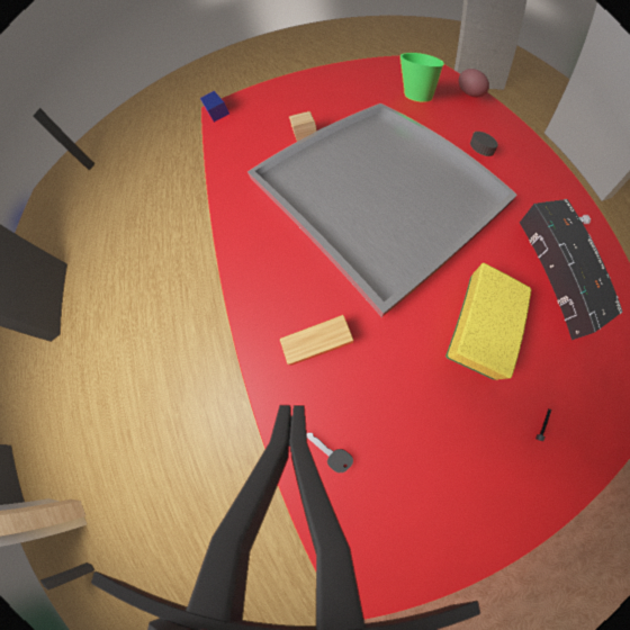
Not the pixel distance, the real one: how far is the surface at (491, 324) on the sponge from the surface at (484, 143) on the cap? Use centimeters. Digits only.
29.2
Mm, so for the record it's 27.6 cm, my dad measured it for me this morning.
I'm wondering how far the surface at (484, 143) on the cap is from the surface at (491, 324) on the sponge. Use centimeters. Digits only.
27.6
